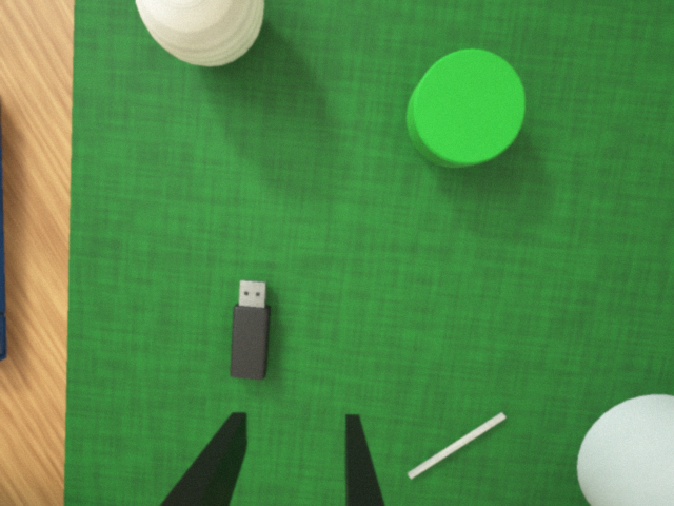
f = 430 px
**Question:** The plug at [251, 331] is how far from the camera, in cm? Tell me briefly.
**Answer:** Depth: 20 centimetres.

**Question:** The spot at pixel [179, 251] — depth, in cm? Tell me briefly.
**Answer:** Estimated at 20.5 centimetres.

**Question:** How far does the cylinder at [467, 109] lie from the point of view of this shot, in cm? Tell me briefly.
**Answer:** Around 17.2 centimetres.

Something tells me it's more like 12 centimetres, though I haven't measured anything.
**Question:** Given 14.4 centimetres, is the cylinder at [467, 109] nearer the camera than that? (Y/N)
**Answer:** N

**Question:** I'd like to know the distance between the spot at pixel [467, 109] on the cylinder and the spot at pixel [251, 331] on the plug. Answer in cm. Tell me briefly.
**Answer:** Somewhere around 13.5 centimetres.

